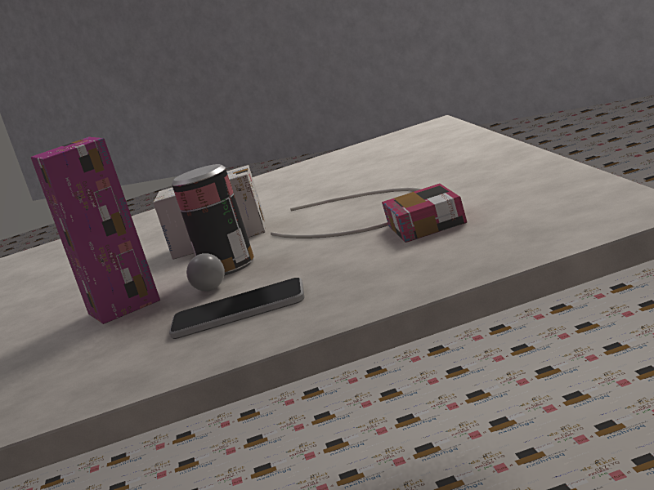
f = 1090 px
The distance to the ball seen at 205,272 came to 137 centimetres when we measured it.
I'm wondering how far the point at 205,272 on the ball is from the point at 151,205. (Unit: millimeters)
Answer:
4812 millimeters.
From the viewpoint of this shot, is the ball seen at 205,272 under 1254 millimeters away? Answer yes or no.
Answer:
No.
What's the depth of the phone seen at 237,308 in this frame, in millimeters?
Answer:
1257 millimeters.
